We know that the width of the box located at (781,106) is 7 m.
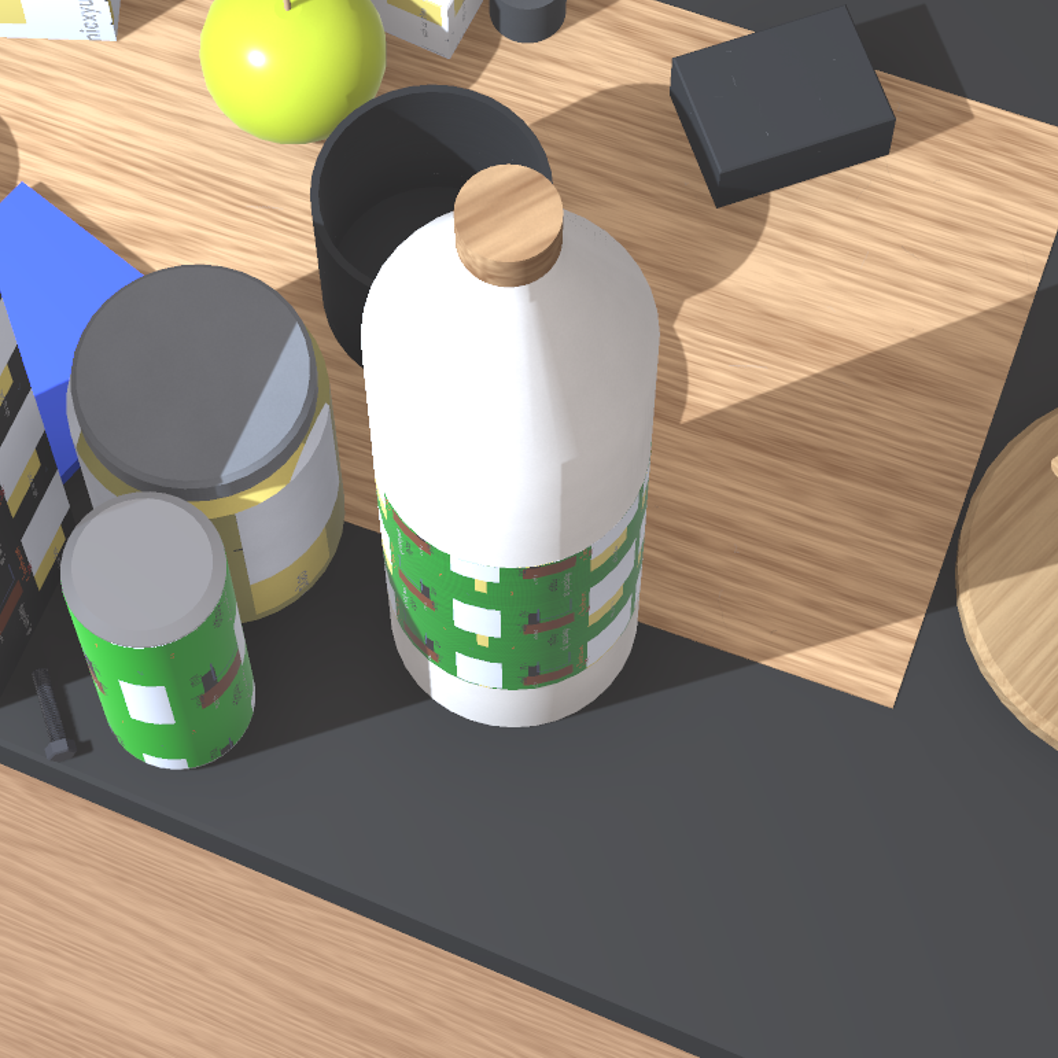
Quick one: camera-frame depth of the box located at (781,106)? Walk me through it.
7 m can't be right, so I'll go by the picture.
Real size ≈ 7.3 cm
Opposite edges: (686, 135), (876, 76)
Apparent size = sqrt((876 - 686)^2 + (135 - 76)^2) = 199 px
Focal length ≈ 3530 px
Distance from the camera = focal length * real size / apparent size = 3530 * 7.3 / 199 = 129.5 cm
